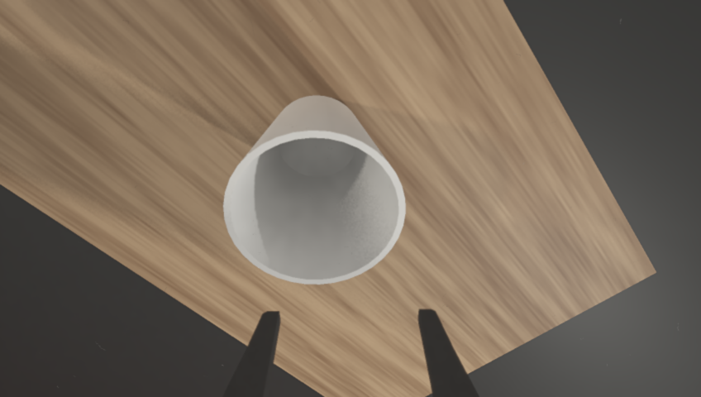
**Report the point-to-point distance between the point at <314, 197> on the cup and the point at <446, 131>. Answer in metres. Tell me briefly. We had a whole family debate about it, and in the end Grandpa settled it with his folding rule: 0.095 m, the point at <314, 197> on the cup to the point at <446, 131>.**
No need to estimate: it's 0.095 m.

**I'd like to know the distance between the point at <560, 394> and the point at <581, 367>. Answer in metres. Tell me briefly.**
I get 0.042 m.

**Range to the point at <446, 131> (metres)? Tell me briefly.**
The depth is 0.261 m.

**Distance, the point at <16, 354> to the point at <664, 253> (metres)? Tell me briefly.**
Straight line: 0.541 m.

